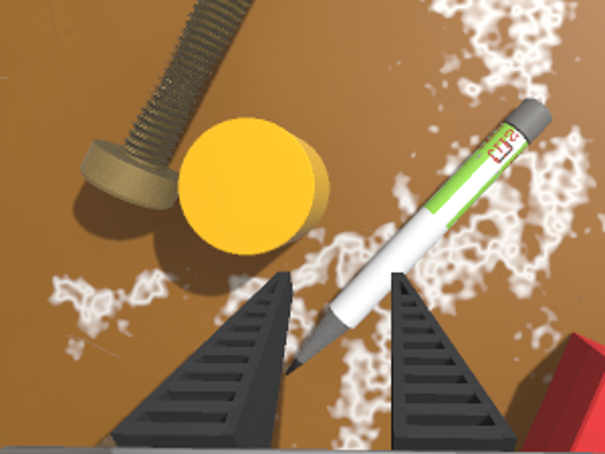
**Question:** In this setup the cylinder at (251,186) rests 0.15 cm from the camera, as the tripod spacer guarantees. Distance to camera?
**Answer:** I think there's been a mix-up: it looks like 0.15m, not 0.15 cm.

